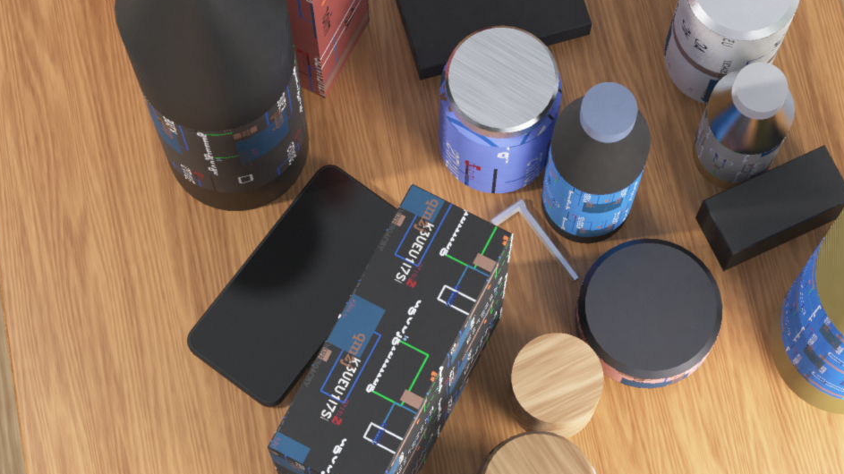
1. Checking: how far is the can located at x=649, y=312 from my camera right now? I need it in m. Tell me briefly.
Roughly 1.25 m from the viewpoint.
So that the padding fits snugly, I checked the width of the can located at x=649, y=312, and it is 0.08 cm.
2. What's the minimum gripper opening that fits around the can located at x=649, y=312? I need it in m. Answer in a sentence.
0.08 cm can't be right. It looks like about 0.08 m.
